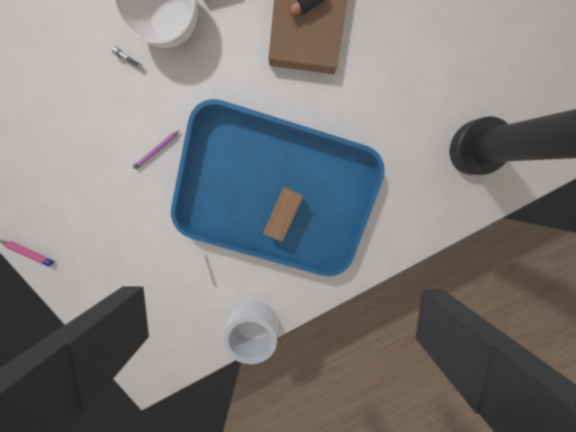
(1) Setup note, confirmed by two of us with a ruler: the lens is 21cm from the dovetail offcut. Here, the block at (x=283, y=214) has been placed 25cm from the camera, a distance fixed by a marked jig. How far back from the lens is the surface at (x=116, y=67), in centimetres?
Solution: around 24.7cm
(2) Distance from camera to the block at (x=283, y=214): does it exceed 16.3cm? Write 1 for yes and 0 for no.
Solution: 1
